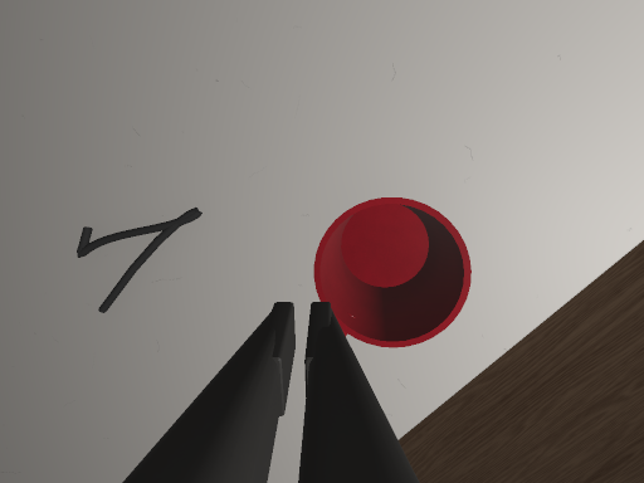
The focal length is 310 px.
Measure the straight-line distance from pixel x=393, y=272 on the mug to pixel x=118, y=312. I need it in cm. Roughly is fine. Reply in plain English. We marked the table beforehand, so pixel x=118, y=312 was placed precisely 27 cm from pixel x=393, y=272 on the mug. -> 27 cm
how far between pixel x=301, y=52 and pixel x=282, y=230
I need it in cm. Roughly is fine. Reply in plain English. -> 14 cm
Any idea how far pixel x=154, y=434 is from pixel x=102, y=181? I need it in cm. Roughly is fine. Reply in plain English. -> 26 cm
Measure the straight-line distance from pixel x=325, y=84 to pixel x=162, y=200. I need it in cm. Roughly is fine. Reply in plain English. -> Straight line: 18 cm.
